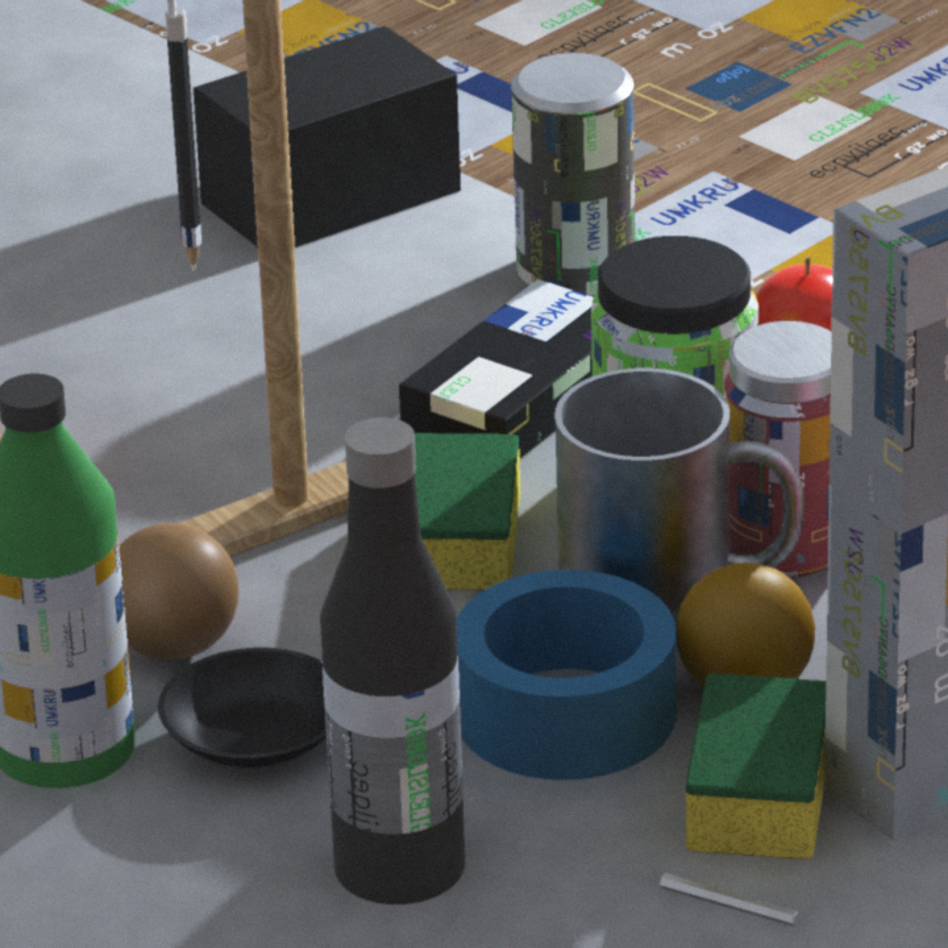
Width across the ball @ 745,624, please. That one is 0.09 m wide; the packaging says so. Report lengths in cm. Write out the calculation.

Real size = 9.0 cm, as given
Answer: 9.0 cm
